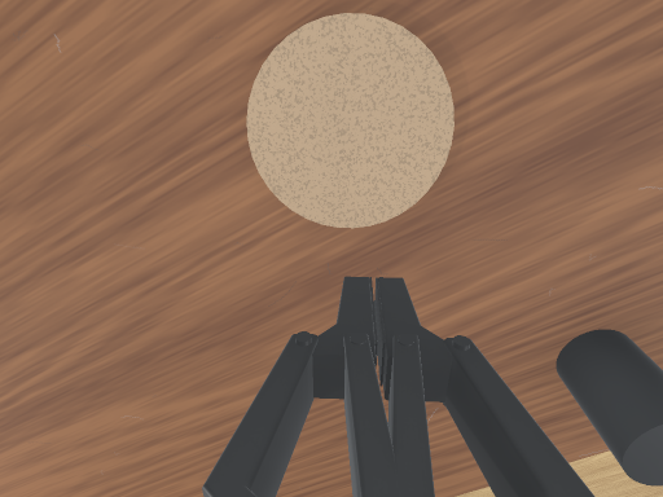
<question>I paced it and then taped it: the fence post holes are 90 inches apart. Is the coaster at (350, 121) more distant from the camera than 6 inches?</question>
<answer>yes</answer>
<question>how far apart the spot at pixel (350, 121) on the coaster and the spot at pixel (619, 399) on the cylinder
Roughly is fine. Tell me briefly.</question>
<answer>7 inches</answer>
